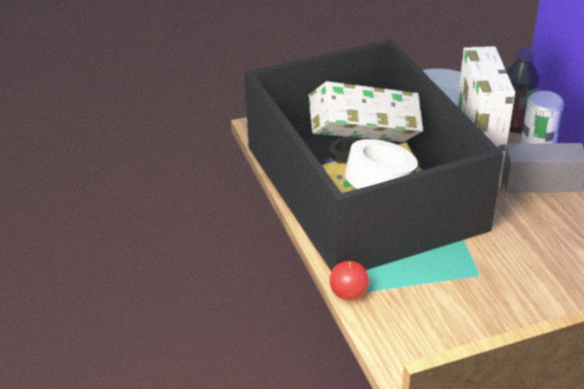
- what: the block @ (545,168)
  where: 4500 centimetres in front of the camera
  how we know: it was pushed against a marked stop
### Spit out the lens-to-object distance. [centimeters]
That 4500 centimetres doesn't fit this picture. I'd estimate 181 centimetres.

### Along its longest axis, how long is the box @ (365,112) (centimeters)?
20 centimetres.

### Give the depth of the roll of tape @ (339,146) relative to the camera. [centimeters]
177 centimetres.

